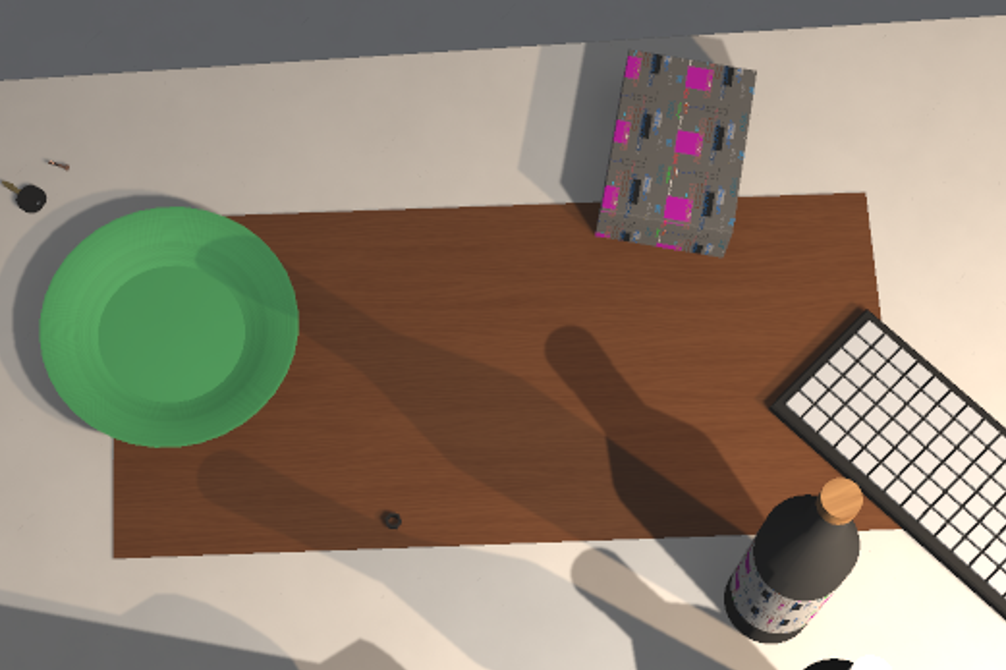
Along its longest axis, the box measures 0.17 m.
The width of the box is 0.12 m.
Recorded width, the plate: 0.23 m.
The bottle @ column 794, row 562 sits 1.52 m from the camera.
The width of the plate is 0.23 m.
